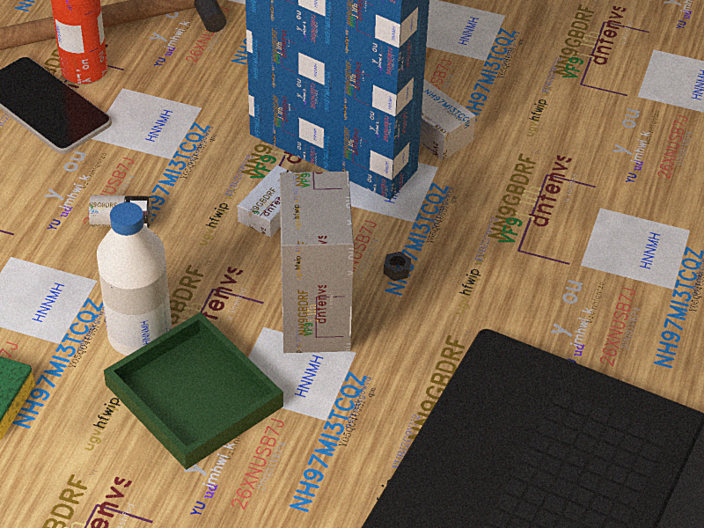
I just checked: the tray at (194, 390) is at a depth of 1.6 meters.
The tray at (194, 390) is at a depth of 1.6 meters.
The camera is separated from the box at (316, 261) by 1.54 meters.
